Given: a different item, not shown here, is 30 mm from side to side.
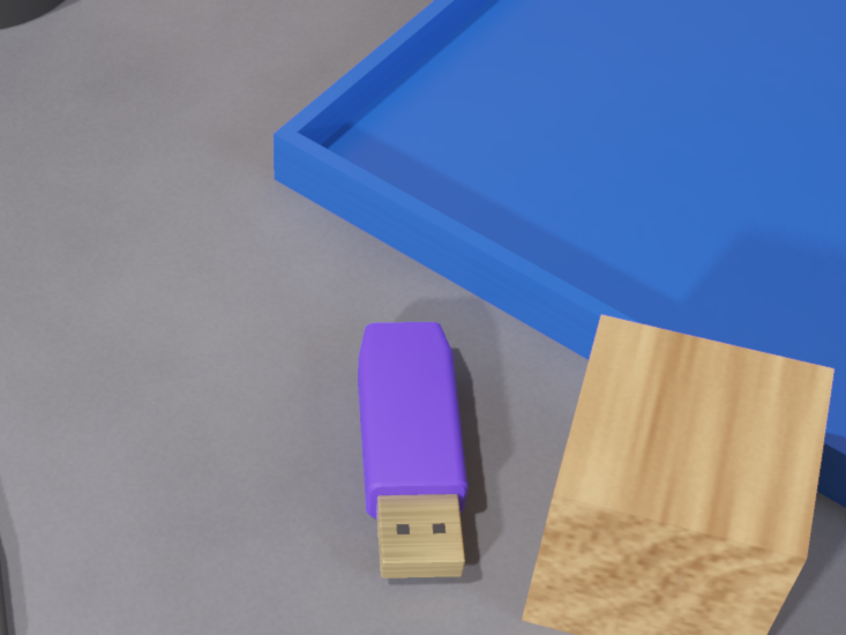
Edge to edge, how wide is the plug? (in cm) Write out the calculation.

Distance from the camera ≈ 22.5 cm
Edge pixels: (363, 453), (462, 446)
Span in pixels = √((462 - 363)² + (453 - 446)²) = 99 px
Focal length ≈ 1490 px
Real span = distance from the camera · span in pixels / focal length = 22.5 · 99 / 1490 = 1.5 cm
